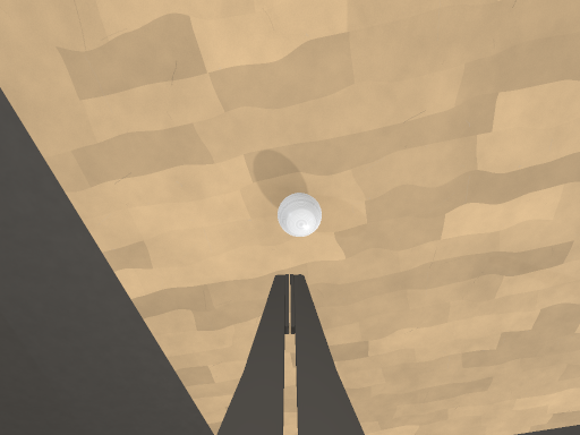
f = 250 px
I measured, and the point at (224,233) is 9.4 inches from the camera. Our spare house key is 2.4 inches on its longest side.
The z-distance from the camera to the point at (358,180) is 8.7 inches.
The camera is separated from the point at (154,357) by 44.2 inches.
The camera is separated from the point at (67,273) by 36.1 inches.
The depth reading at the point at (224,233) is 9.4 inches.
